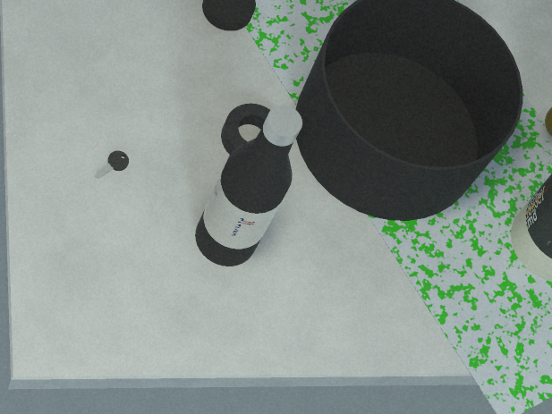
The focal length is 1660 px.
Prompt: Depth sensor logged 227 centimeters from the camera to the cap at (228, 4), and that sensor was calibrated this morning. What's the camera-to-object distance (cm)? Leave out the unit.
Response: 227

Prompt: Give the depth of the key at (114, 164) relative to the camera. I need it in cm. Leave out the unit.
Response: 214

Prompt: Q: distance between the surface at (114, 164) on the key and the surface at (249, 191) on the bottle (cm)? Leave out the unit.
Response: 26

